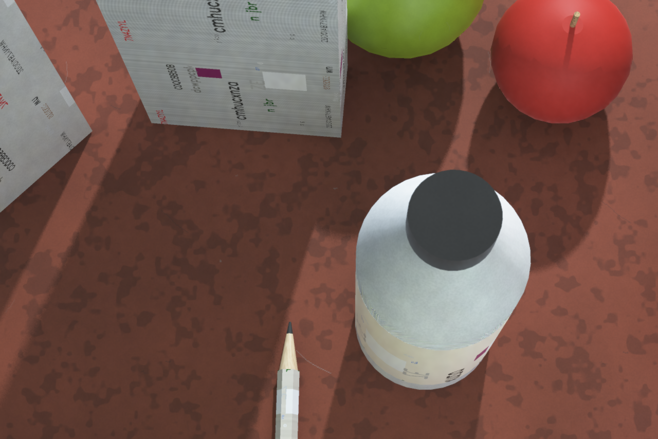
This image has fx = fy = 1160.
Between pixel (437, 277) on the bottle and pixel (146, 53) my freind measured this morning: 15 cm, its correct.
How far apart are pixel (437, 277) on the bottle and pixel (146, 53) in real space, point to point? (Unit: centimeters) 15 cm
